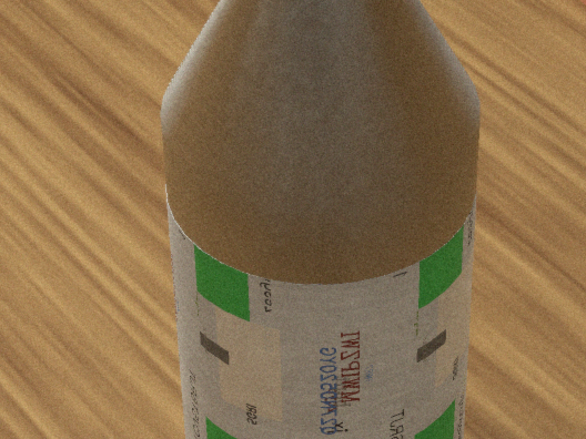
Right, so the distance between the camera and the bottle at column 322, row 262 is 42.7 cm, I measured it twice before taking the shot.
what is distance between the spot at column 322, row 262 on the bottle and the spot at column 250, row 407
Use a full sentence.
The segment joining the spot at column 322, row 262 on the bottle and the spot at column 250, row 407 has a length of 5 cm.

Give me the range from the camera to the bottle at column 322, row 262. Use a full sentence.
The bottle at column 322, row 262 is at a depth of 42.7 cm.

